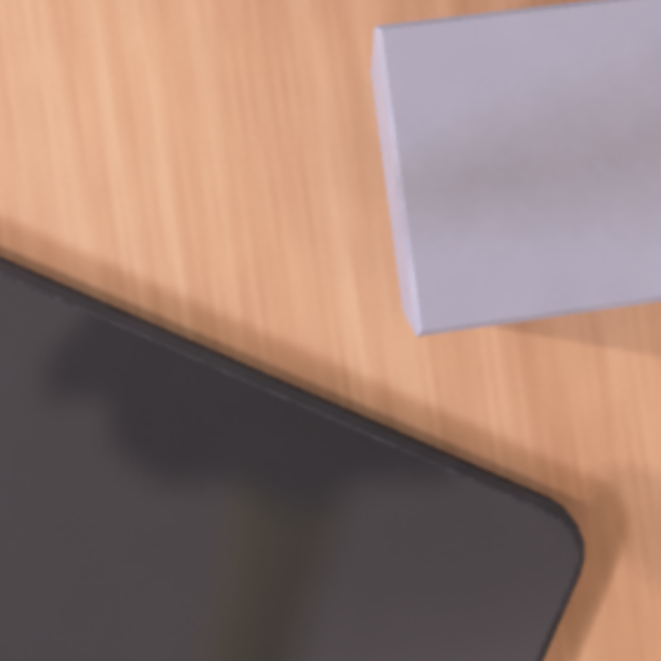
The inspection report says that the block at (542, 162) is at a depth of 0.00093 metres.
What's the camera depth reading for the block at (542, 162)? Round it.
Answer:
That 0.00093 metres doesn't fit this picture. I'd estimate 0.15 metres.
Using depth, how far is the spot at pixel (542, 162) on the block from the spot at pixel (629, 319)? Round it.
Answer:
0.06 metres
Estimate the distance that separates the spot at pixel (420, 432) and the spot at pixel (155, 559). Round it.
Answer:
0.05 metres
